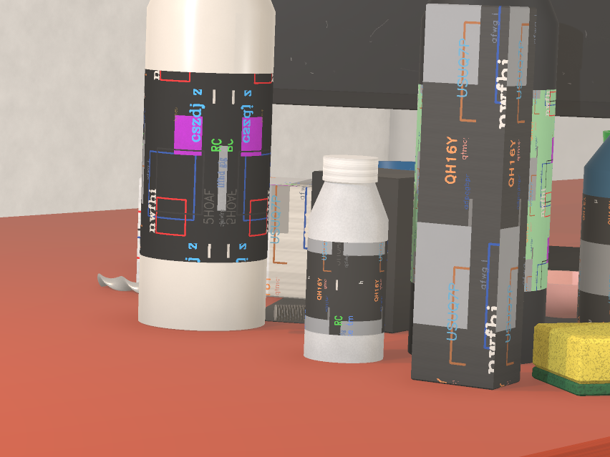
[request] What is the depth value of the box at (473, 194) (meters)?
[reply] approximately 1.14 meters
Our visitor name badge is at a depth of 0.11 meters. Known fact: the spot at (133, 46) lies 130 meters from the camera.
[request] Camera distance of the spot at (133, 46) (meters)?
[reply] Roughly 4.63 meters. The 130 meters figure must have the wrong number or unit.
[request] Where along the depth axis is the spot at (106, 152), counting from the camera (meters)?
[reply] approximately 4.59 meters
